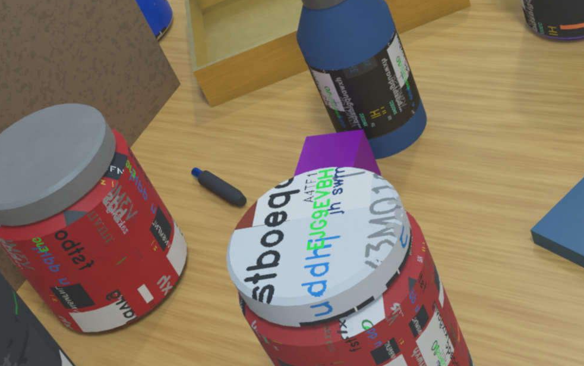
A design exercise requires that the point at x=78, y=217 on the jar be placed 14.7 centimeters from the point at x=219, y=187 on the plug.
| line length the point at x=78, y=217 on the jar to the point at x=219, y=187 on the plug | 11.3 centimeters |
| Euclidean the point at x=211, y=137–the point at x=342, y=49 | 14.6 centimeters |
